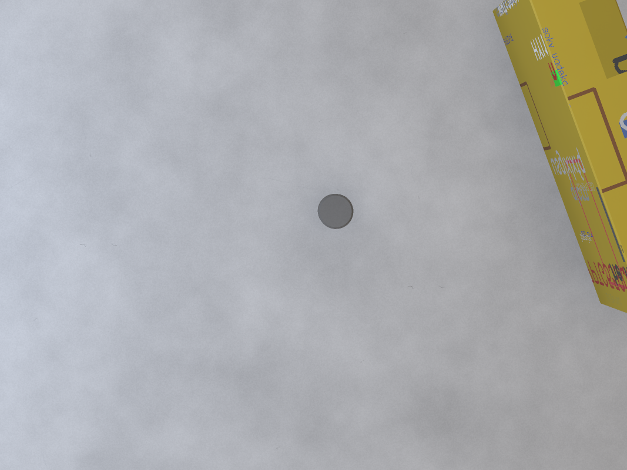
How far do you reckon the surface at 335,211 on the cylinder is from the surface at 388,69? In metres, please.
Estimated: 0.089 meters.
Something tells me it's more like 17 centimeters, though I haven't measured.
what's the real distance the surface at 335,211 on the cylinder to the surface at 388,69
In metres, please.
About 0.089 meters apart.
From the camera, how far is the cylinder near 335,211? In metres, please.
Around 0.684 meters.
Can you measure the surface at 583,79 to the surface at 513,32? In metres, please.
About 0.074 meters.
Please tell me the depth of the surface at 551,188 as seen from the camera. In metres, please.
I'd say 0.711 meters.
